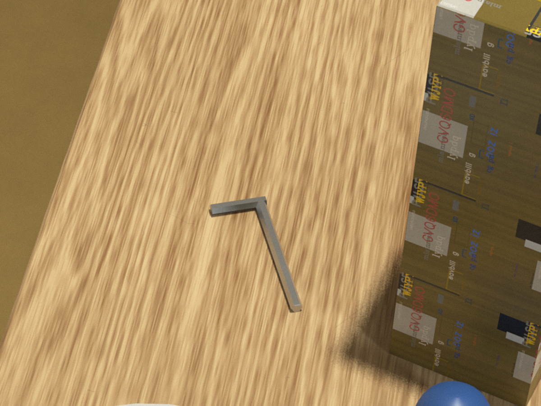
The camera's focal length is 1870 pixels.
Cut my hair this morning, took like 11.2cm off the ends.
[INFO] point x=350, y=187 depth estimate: 94.6cm.
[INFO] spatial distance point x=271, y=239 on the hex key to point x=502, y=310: 14.3cm.
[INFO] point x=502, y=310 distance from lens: 81.5cm.
